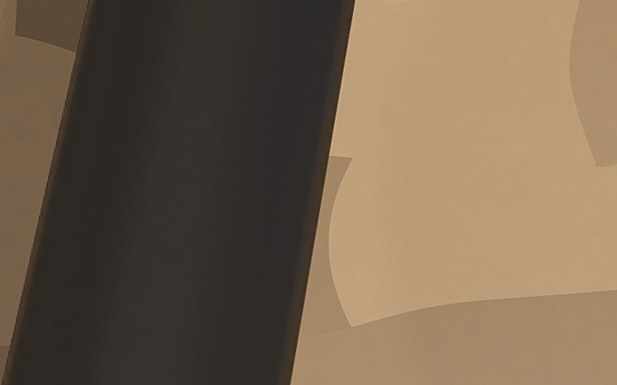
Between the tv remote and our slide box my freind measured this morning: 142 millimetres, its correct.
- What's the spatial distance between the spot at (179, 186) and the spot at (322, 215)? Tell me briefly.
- Measured in 3D, the distance from the spot at (179, 186) to the spot at (322, 215) is 275 millimetres.
